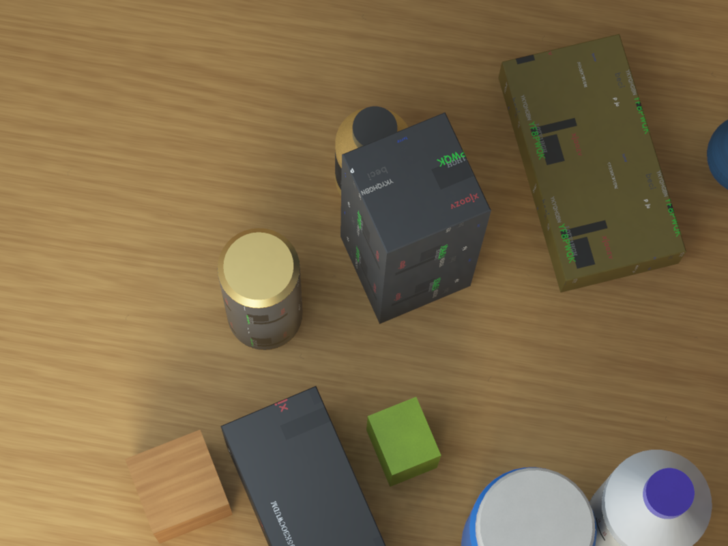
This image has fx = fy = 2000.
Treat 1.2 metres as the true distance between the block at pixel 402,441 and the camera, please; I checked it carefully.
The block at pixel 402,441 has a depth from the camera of 1.2 metres.
